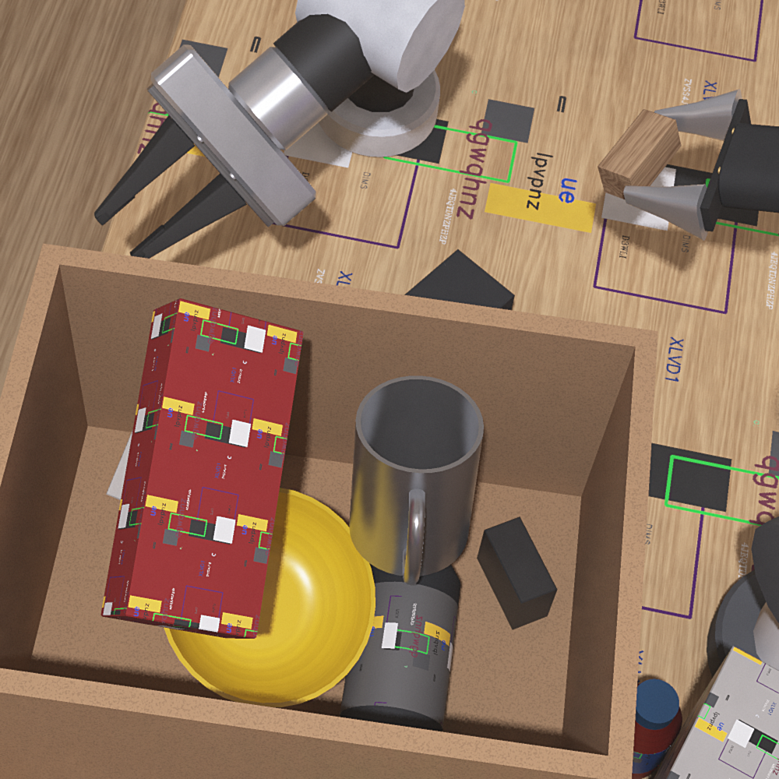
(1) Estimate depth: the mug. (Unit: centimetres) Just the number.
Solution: 106.8
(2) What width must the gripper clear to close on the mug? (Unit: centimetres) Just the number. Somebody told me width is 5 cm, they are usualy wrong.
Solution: 7.8
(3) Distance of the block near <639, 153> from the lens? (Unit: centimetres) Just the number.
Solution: 116.8
